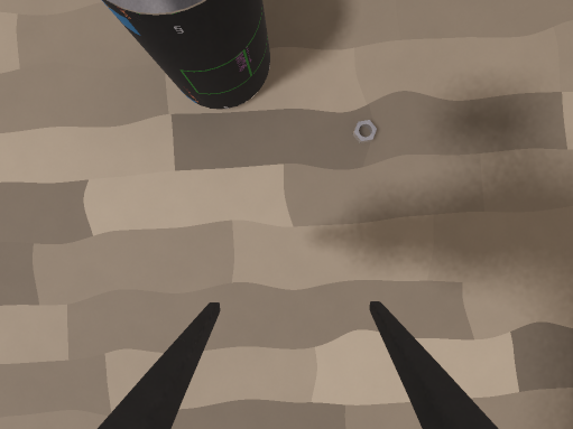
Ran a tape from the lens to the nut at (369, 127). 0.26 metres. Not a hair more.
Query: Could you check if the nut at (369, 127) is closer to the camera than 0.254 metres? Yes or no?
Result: no
